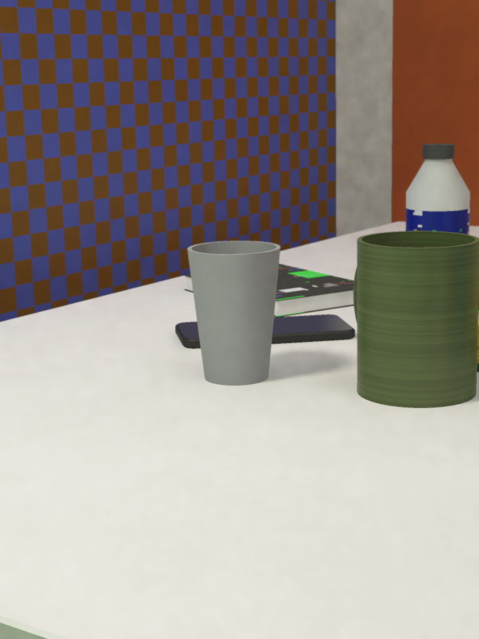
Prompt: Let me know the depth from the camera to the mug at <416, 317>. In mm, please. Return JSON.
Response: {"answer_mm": 780}

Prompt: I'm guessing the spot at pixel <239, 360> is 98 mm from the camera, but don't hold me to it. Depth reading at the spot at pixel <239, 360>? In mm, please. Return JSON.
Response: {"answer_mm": 851}

